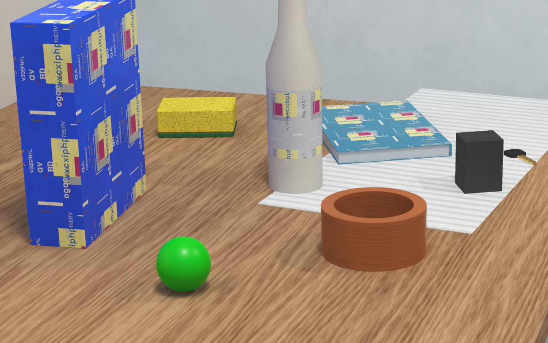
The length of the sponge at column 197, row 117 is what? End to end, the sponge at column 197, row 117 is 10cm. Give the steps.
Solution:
Actual size = 10.0 cm (given)
So the length is 10.0 cm.
